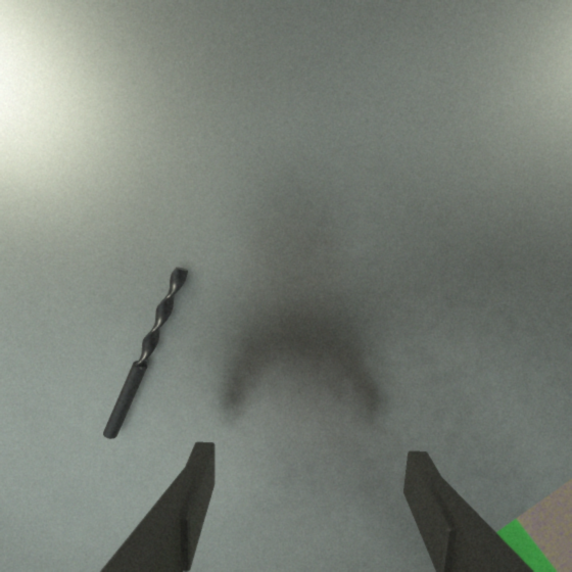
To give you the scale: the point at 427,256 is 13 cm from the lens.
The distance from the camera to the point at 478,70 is 11.9 cm.
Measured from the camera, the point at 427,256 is 13 cm away.
